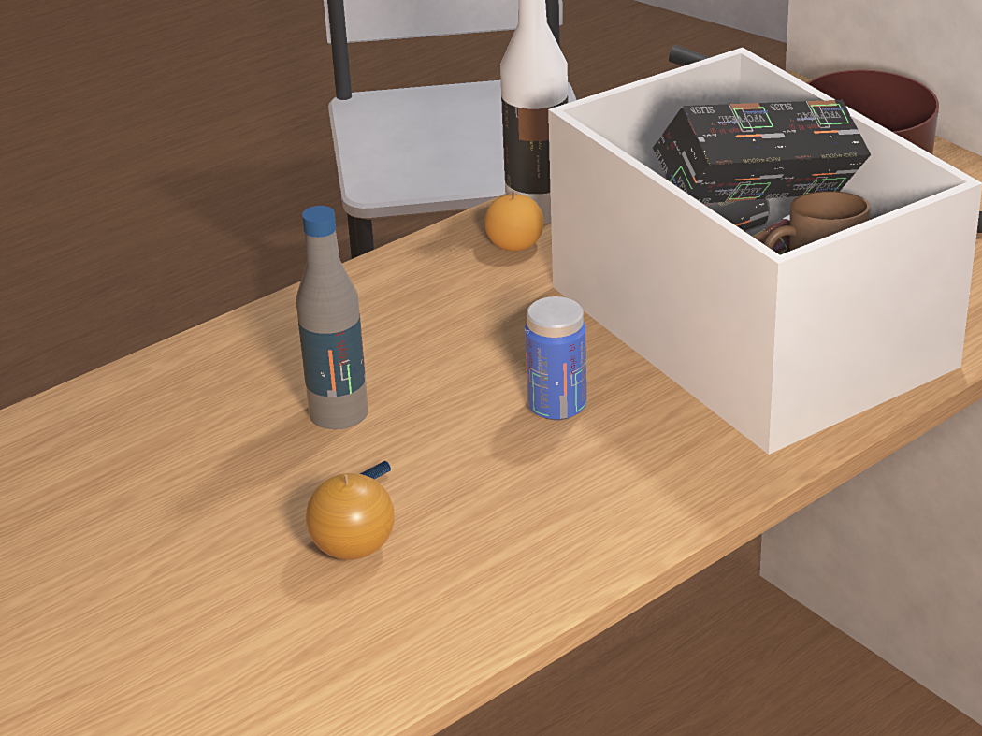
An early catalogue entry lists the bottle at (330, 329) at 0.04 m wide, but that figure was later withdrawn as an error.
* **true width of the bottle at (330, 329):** 0.06 m
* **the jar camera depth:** 1.92 m
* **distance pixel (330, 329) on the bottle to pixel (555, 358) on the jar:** 0.22 m
